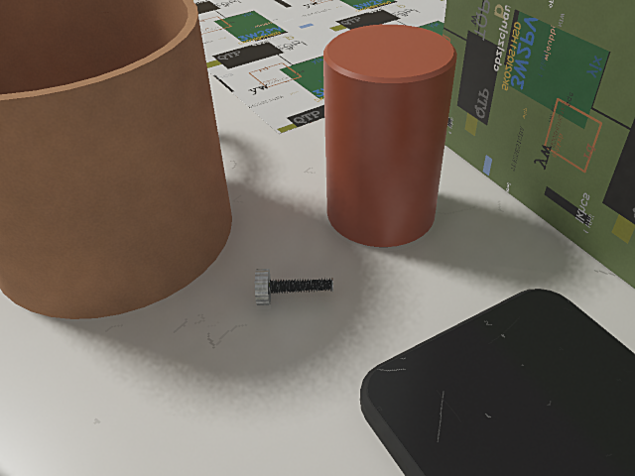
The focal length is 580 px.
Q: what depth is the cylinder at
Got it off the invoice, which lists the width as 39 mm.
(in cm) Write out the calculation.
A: Real size = 3.9 cm (given)
Opposite edges: (325, 135), (445, 135)
Apparent size = 445 - 325 = 120 px
Distance from the camera = focal length * real size / apparent size = 580 * 3.9 / 120 = 18.9 cm
